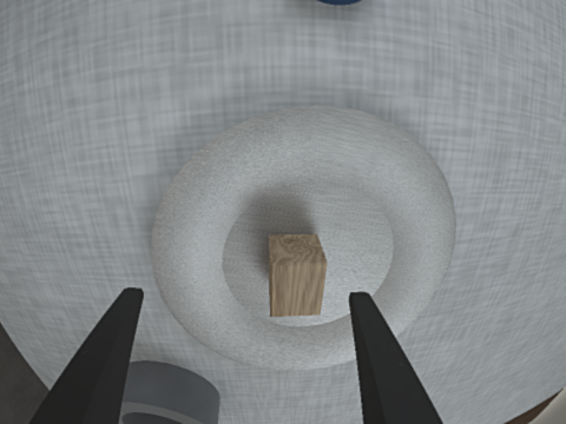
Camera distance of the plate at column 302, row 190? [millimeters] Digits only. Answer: 170
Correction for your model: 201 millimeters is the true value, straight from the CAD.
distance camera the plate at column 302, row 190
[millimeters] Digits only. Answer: 201
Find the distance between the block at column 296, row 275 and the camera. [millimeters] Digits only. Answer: 182
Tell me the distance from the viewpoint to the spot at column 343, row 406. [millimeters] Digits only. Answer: 339
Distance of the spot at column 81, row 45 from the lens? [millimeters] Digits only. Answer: 148
